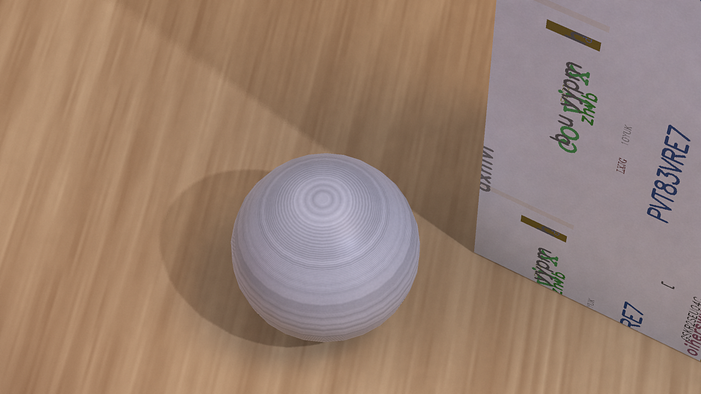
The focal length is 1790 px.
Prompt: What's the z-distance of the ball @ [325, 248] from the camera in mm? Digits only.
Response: 510

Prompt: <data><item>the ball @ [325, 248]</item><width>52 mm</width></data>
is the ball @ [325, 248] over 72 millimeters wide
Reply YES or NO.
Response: NO

